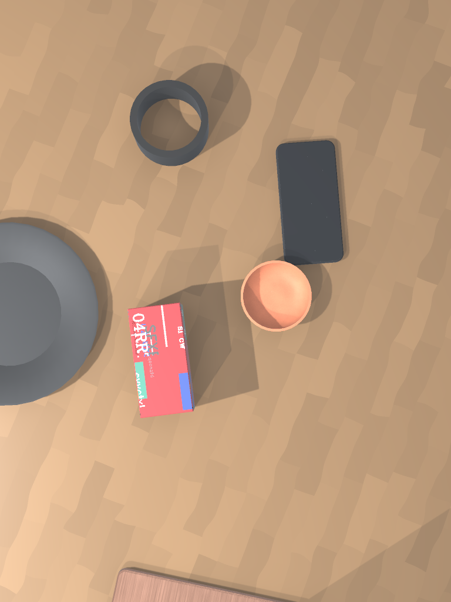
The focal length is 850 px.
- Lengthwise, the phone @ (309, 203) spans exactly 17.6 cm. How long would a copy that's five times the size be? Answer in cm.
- It works out to 88 cm.
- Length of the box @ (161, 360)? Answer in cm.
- It's 14.4 cm long.
